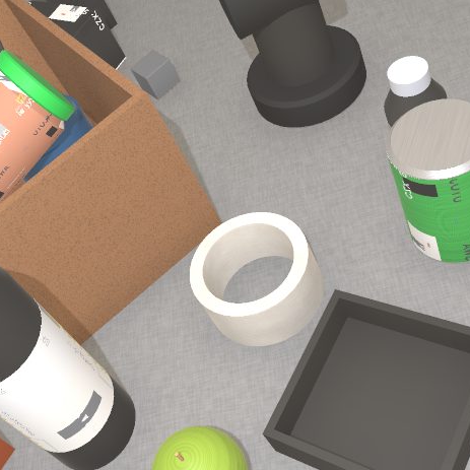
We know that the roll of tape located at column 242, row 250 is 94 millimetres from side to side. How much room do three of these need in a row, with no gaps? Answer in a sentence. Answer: That comes to 282 millimetres.
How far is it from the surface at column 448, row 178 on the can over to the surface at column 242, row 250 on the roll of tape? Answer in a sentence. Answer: It comes to 198 millimetres.
